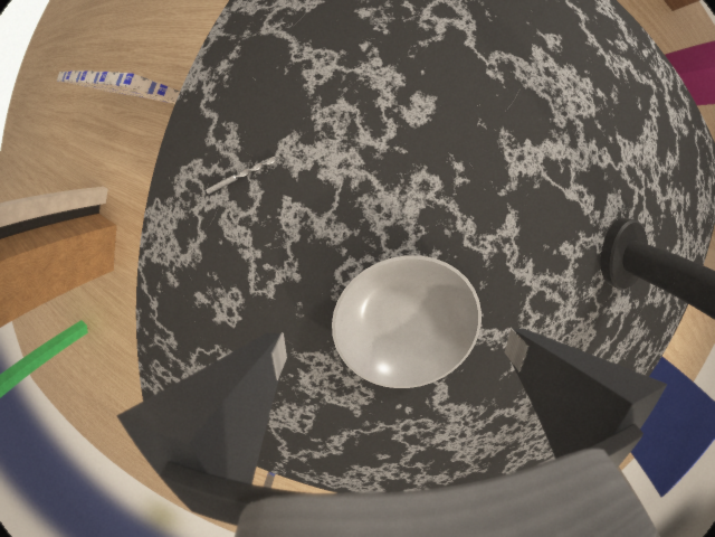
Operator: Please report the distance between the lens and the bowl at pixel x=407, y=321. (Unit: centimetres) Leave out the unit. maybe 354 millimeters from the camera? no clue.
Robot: 26.5
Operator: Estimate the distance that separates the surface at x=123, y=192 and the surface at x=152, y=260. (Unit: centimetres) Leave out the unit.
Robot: 126.5
